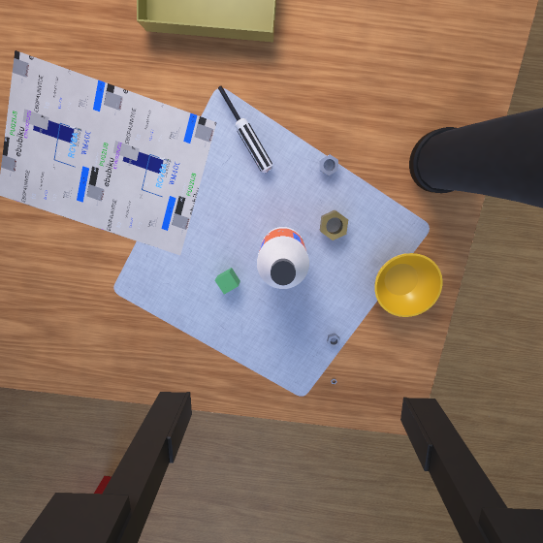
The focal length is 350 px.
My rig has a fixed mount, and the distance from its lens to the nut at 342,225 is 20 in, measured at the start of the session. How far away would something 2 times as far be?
40 in

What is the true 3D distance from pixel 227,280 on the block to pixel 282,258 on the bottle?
5.6 in

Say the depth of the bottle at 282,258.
16.2 in

